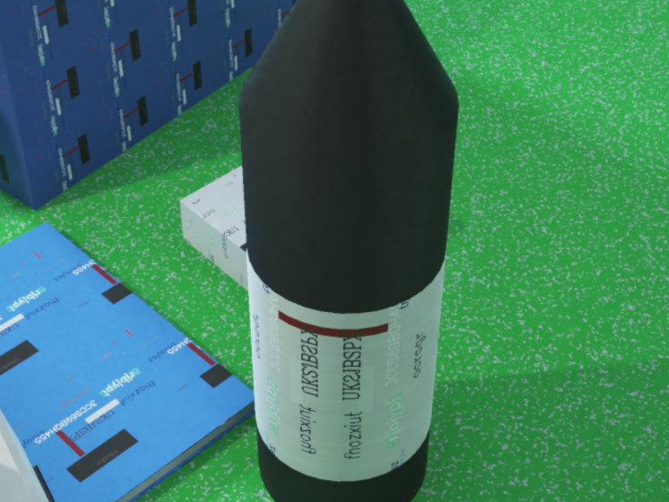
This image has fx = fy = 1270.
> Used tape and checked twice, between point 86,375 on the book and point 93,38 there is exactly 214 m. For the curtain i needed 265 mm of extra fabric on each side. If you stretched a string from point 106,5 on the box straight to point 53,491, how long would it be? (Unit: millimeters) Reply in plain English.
Approximately 301 mm.
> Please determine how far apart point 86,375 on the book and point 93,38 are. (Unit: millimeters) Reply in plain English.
It looks closer to 214 mm, so I'd double-check that 214 m.
